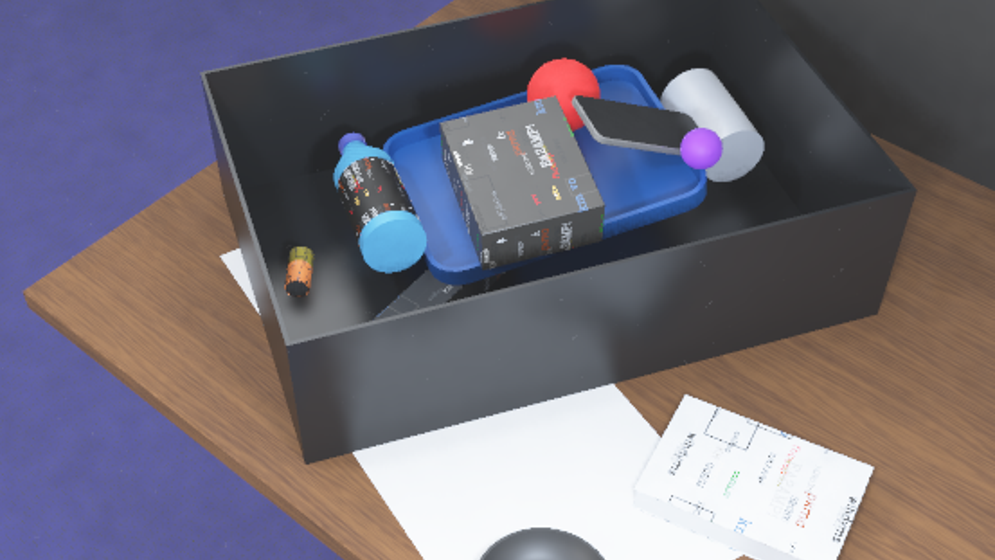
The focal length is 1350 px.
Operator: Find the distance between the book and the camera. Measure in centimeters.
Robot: 119.5 cm
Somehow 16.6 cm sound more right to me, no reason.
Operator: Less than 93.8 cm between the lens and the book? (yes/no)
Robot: no
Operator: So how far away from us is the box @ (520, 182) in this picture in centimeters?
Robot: 131.6 cm
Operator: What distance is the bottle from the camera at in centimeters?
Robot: 133.1 cm
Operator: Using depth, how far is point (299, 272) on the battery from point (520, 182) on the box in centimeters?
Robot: 25.4 cm
